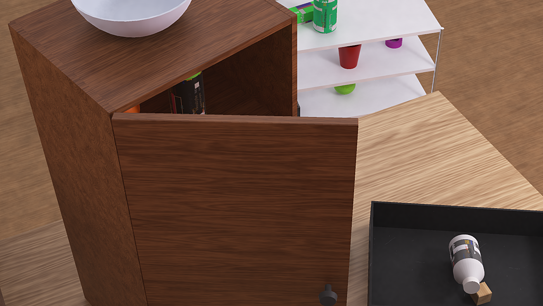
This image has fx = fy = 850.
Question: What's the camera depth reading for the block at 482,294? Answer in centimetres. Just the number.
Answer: 160

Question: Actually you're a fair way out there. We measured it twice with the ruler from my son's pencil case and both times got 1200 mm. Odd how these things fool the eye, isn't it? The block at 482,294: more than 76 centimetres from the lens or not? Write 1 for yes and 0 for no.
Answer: 1

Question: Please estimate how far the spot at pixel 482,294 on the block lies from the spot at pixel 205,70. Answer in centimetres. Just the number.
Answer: 50

